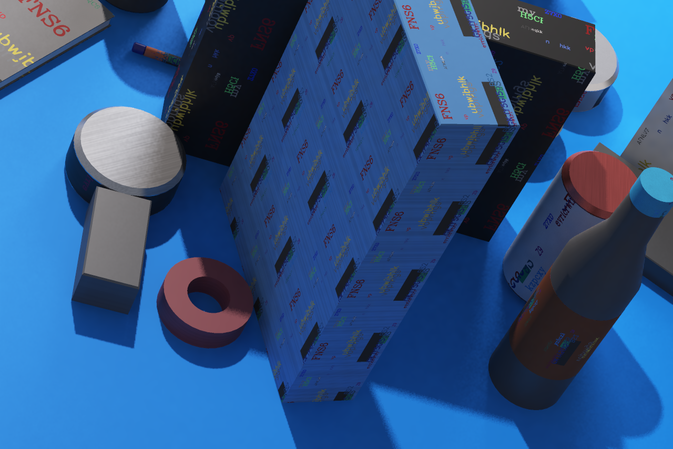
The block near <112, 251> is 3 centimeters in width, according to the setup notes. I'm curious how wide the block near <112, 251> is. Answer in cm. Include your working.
Physical size: about 3.0 cm (given)
So the width is 3.0 cm.
